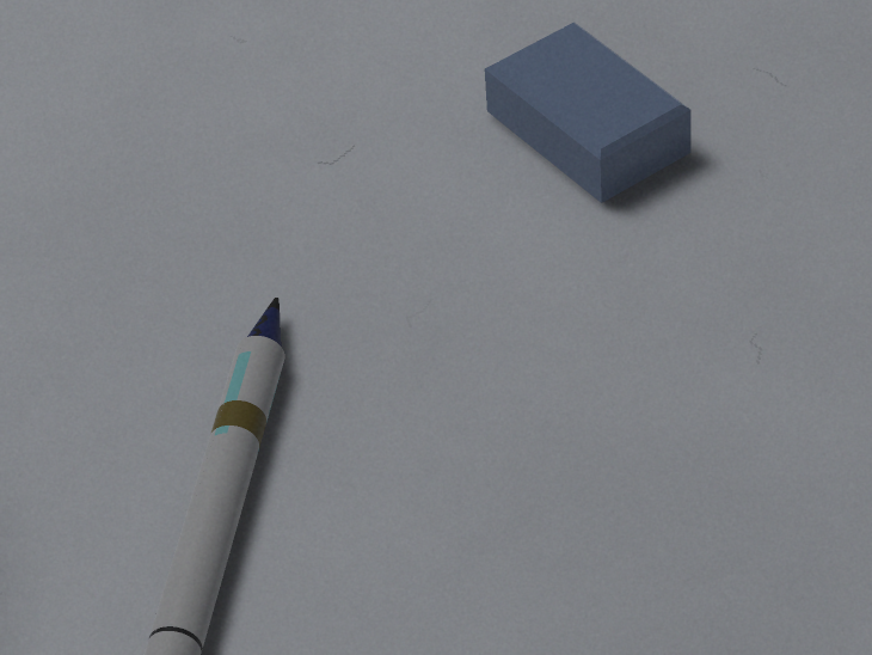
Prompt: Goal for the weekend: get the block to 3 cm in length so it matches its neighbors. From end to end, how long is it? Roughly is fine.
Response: It measures roughly 4 cm.

